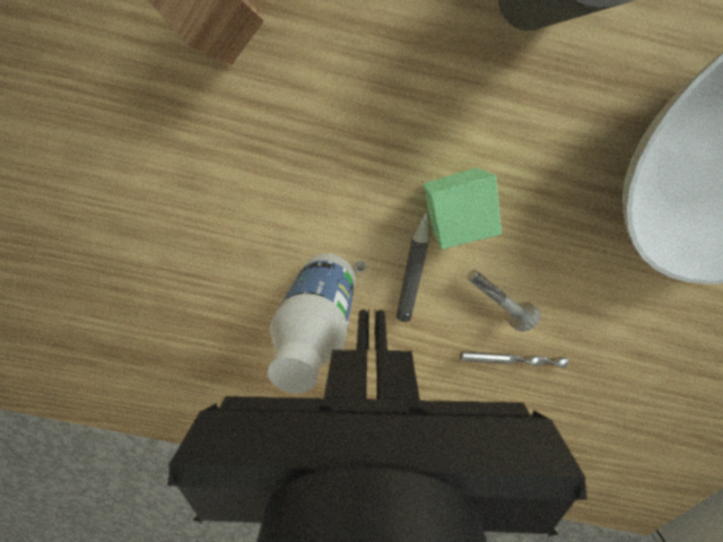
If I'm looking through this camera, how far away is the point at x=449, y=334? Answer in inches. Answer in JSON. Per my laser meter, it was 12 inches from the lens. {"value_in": 12}
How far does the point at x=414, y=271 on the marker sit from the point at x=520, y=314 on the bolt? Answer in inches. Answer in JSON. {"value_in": 4.3}
